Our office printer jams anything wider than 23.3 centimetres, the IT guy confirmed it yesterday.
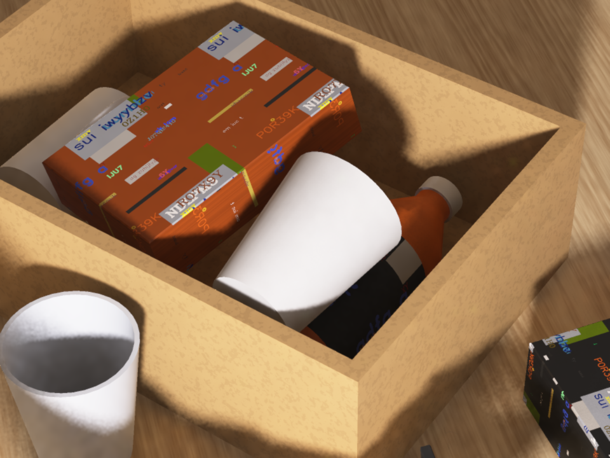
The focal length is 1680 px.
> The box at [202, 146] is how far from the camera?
105.7 centimetres
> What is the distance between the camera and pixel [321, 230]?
97.6 centimetres
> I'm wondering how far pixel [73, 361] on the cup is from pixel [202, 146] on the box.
15.6 centimetres
